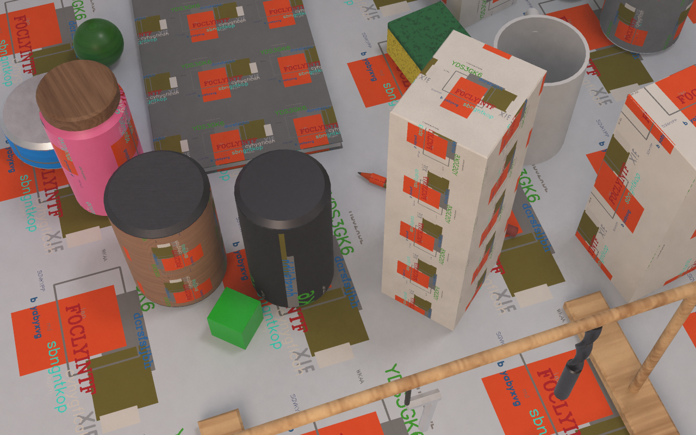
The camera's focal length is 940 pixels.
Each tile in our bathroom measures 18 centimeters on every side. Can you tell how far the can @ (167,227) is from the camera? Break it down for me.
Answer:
Real span ≈ 7.2 cm
Edge pixels: (120, 248), (215, 209)
Span in the image = sqrt((215 - 120)^2 + (248 - 209)^2) = 103 px
Depth = focal length * real span / span in the image = 940 * 7.2 / 103 = 65.7 cm
